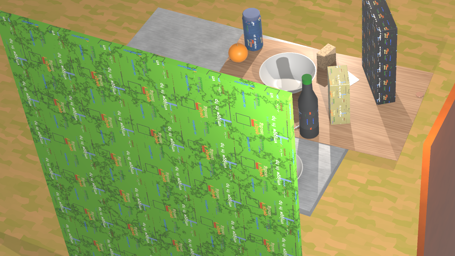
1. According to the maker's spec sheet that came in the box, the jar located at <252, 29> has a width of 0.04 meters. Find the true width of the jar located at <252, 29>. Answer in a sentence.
It's 0.04 meters.
